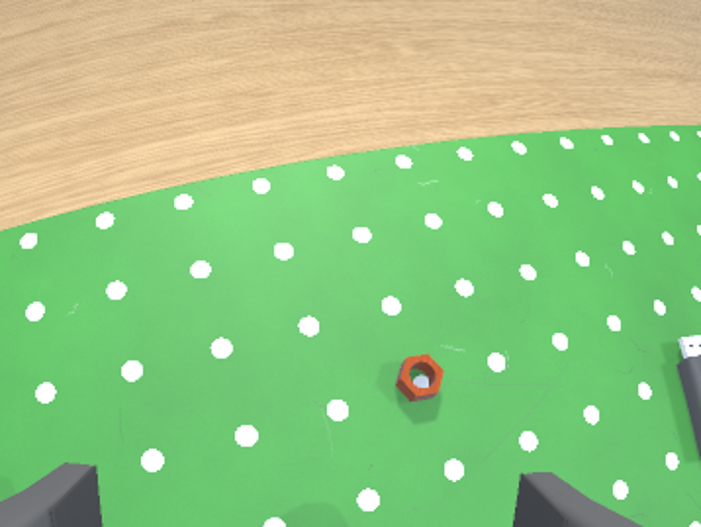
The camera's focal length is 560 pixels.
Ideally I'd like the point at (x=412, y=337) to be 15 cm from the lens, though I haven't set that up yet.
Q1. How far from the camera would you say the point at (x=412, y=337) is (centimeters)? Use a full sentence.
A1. Measured from the camera, the point at (x=412, y=337) is 18.2 cm away.

